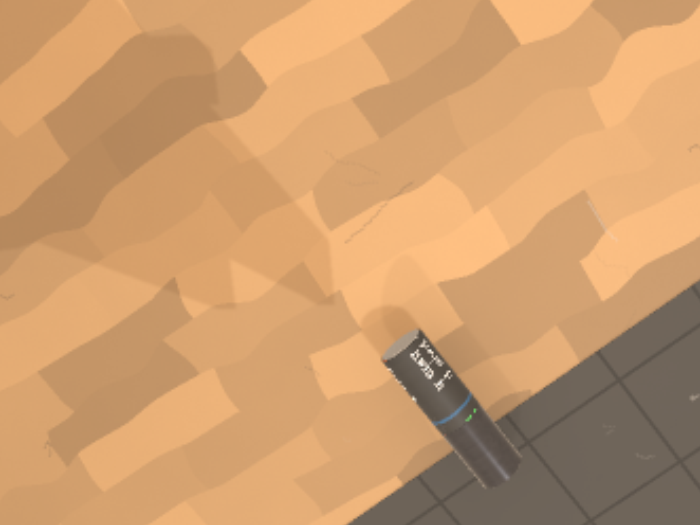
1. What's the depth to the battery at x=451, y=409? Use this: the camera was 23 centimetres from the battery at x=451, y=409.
23 centimetres
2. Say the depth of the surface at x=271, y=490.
roughly 26 centimetres
